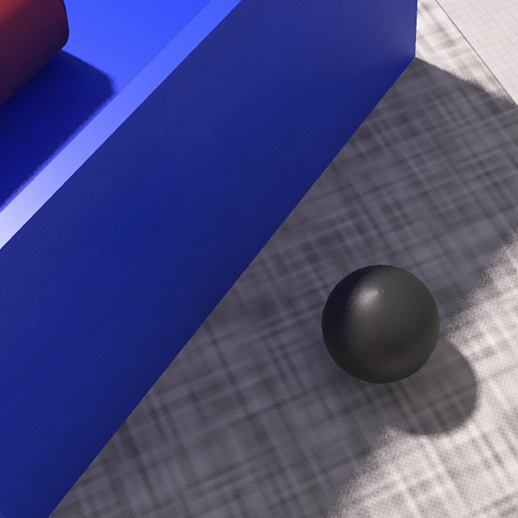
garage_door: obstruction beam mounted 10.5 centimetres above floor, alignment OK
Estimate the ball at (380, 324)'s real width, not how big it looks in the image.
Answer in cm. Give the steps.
Distance from the camera ≈ 36.4 cm
Edges: (321, 324), (439, 324)
Size in the image = 439 − 321 = 118 px
Focal length ≈ 1070 px
Actual size = distance from the camera × size in the image ÷ focal length = 36.4 × 118 ÷ 1070 = 4.0 cm
